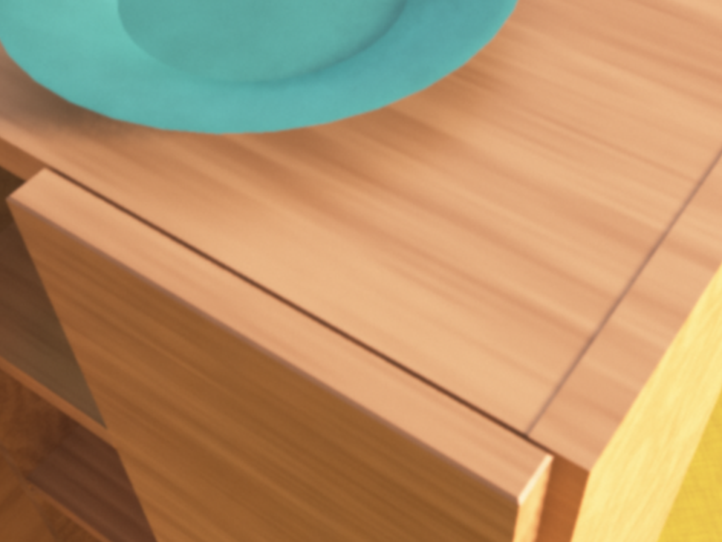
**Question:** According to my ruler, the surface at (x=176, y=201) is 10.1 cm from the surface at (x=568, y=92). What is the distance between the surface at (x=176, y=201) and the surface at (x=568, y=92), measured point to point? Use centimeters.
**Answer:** 10.1 cm

